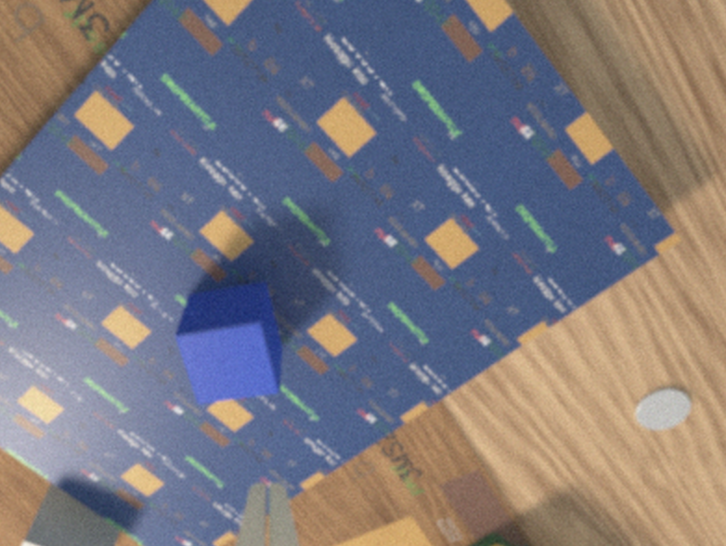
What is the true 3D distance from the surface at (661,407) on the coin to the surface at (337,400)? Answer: About 135 mm apart.
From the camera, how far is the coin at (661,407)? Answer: The coin at (661,407) sits about 289 mm away.
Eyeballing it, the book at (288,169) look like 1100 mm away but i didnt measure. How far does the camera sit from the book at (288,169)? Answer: Roughly 215 mm.
